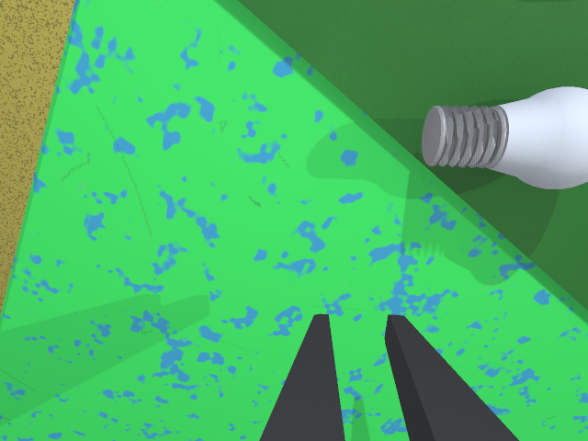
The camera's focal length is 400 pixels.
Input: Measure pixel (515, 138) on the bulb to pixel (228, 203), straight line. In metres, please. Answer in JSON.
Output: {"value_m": 0.073}
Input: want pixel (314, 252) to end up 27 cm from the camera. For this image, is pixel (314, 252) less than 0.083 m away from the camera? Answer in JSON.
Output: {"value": false}
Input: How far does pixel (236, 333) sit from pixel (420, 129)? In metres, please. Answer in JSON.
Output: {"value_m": 0.088}
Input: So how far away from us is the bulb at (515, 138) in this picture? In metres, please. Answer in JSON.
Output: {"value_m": 0.083}
